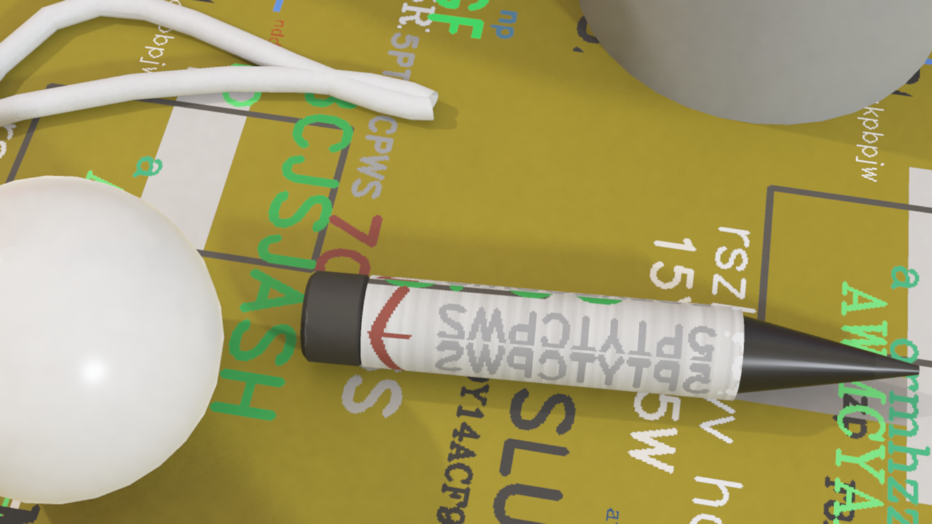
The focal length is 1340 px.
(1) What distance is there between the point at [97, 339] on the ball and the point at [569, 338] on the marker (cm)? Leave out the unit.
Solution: 8.5
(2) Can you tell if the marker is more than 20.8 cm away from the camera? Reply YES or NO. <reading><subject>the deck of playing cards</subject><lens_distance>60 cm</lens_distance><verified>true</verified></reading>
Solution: YES
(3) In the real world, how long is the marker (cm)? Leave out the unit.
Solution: 11.6
